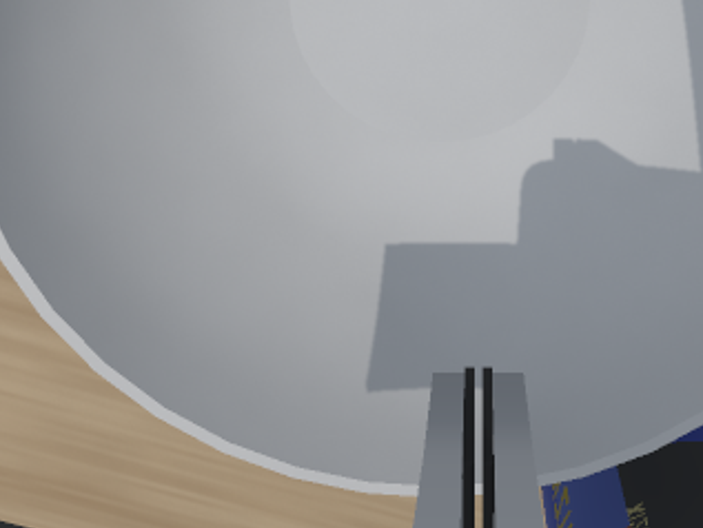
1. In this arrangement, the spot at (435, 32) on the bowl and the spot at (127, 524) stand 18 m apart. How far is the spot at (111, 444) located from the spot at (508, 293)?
13 centimetres
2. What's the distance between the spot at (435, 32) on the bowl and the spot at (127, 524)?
I think there's been a mix-up: it looks like 18 centimetres, not 18 m.
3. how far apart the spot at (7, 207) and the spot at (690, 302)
15 centimetres
